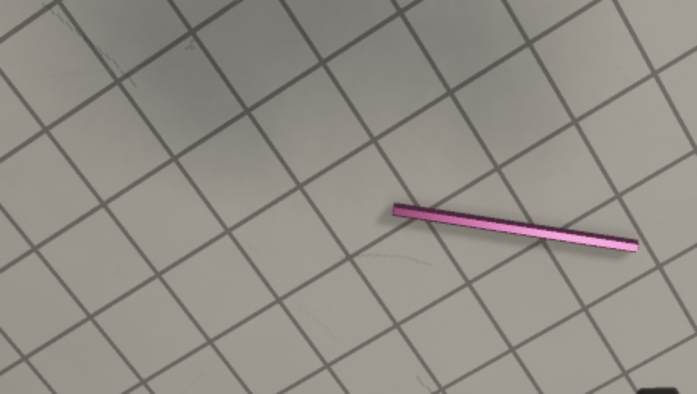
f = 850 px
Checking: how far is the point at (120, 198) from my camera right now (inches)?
Estimated at 9.5in.
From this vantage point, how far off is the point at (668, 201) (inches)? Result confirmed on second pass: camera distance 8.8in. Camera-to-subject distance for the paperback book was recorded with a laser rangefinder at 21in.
The stated value is 8.8in.
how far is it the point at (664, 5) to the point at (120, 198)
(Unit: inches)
Straight line: 6in.
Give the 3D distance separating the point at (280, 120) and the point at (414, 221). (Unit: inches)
Straight line: 1.8in.
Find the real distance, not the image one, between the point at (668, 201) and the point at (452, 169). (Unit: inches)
I get 2.4in.
